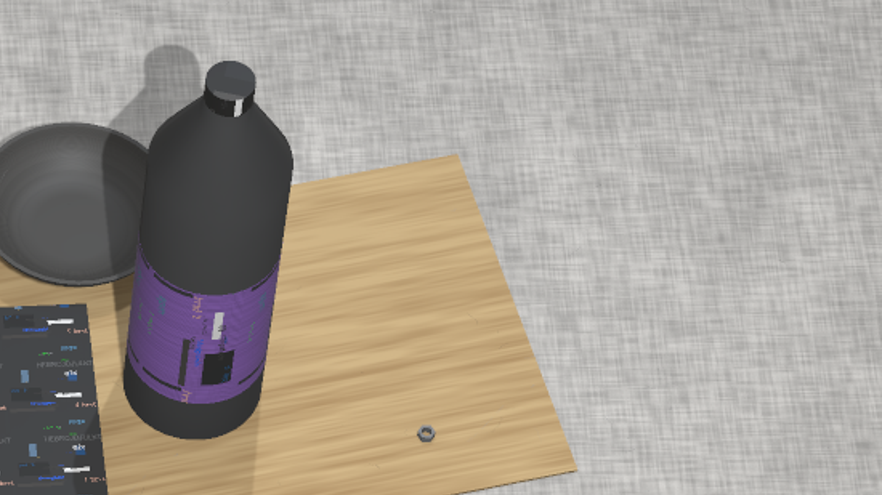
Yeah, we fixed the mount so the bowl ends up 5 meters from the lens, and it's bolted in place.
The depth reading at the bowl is 5 meters.
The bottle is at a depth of 4.69 meters.
